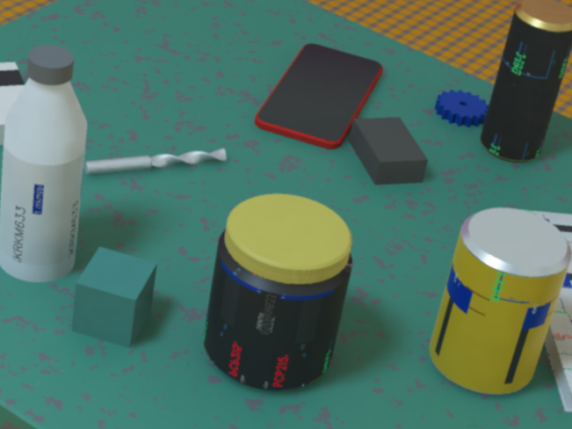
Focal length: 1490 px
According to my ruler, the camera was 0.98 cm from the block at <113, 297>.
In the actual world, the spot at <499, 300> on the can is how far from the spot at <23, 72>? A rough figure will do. 0.51 m
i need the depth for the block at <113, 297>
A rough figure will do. 0.98 cm can't be right. It looks like about 0.98 m.
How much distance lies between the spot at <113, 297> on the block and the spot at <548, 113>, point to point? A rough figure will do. 0.45 m
